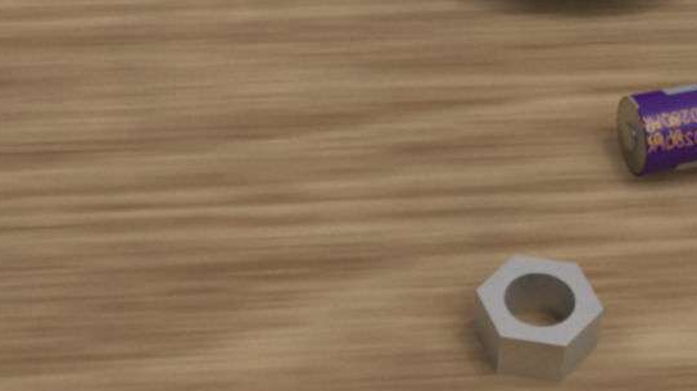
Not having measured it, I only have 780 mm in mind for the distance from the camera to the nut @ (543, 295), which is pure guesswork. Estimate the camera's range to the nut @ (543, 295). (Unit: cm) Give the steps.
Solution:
Physical size ≈ 3.7 cm
Edges: (473, 309), (600, 328)
Size in the image = √((600 − 473)² + (328 − 309)²) = 128 px
Focal length ≈ 2000 px
Distance from the camera = focal length × physical size / size in the image = 2000 × 3.7 / 128 = 57.8 cm
